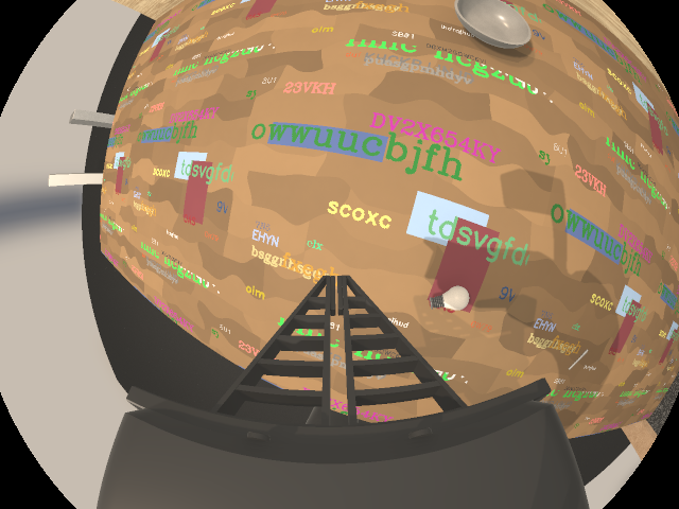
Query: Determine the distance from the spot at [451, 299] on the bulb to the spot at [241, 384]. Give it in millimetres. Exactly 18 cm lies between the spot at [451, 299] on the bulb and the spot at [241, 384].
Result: 180 mm.
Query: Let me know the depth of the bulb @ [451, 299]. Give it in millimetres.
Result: Around 183 mm.
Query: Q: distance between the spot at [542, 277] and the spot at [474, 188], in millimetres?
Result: Around 121 mm.
